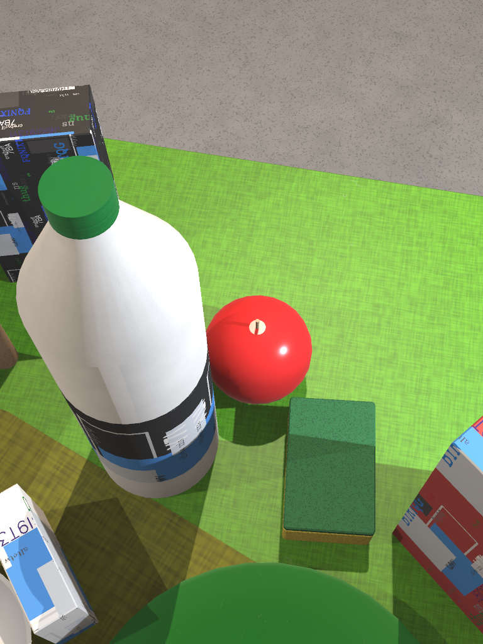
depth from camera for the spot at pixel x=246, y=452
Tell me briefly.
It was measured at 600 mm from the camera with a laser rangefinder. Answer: From what you told me, 600 mm.
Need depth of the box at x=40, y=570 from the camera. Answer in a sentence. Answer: The depth is 493 mm.
